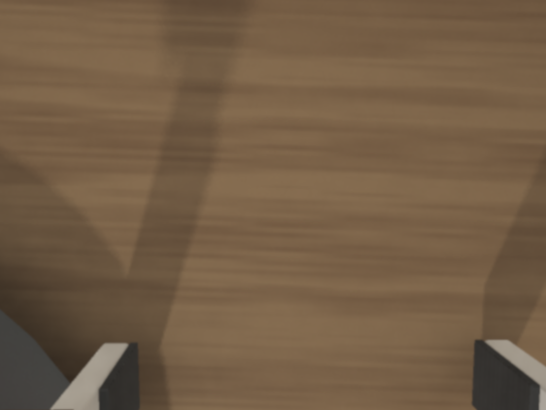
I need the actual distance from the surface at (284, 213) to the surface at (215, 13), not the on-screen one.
6 centimetres.
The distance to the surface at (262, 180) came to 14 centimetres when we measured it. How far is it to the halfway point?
7 centimetres.
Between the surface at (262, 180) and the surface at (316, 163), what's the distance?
1.6 centimetres.
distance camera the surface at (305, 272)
14.2 centimetres.
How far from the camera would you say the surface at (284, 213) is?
14.1 centimetres.
